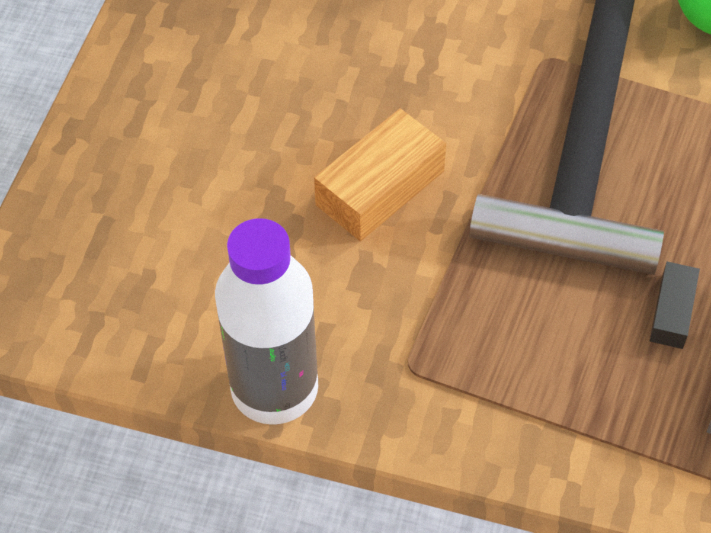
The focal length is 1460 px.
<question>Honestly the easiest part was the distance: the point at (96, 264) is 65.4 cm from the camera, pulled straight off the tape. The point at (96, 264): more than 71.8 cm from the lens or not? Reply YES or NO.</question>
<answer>NO</answer>
